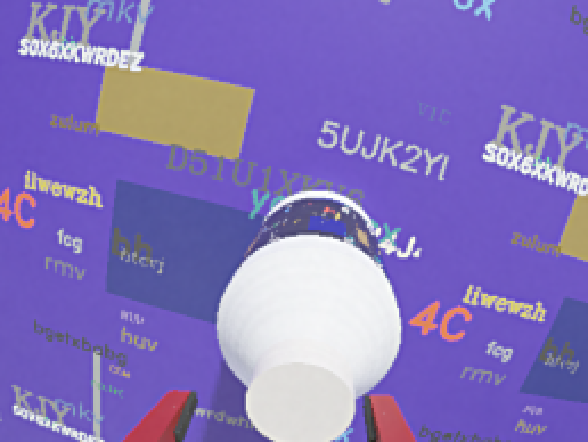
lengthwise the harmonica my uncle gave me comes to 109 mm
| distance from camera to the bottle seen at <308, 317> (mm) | 135 |
